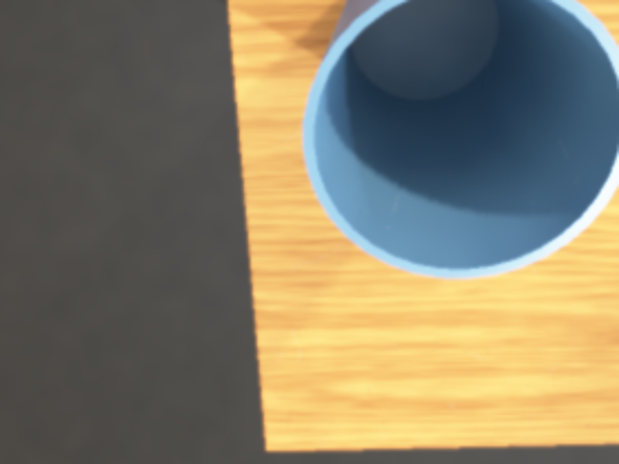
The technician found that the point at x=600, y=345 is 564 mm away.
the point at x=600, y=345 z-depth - 564 mm
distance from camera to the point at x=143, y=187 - 517 mm
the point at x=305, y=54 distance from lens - 478 mm
